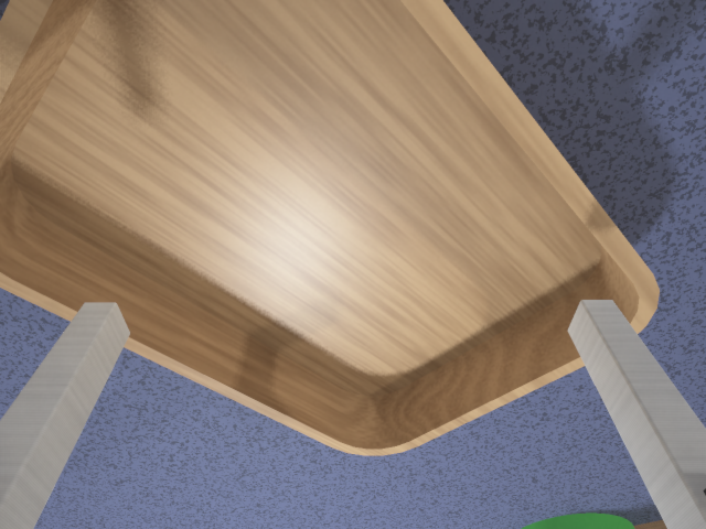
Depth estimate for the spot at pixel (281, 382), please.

The depth is 0.182 m.

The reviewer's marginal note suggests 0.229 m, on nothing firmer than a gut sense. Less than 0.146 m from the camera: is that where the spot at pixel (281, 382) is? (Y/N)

N.

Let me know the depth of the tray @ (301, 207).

Looks like 0.145 m.

